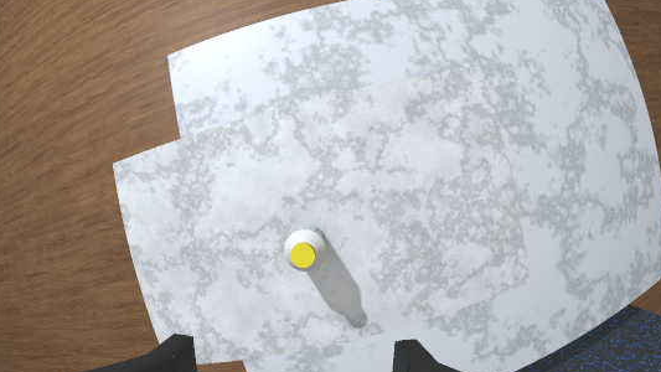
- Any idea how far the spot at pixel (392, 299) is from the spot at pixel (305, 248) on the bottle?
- 20.7 cm
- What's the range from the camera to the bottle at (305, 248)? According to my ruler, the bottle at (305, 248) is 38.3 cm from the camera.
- 38.3 cm
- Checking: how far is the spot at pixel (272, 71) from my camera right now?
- 51.1 cm
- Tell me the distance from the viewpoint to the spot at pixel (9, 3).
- 114 cm
